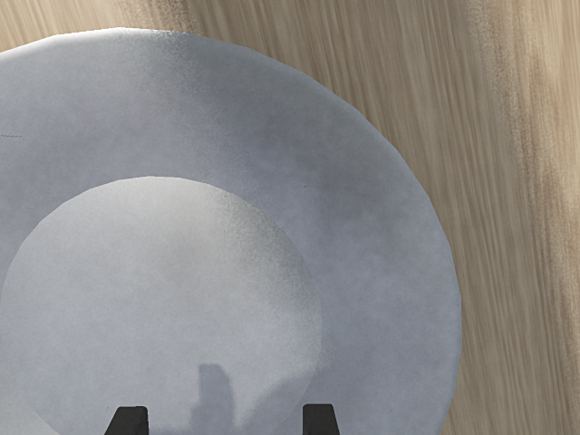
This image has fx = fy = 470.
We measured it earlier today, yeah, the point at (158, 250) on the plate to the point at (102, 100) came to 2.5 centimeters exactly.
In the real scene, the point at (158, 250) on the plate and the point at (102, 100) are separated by 2.5 centimeters, point to point.
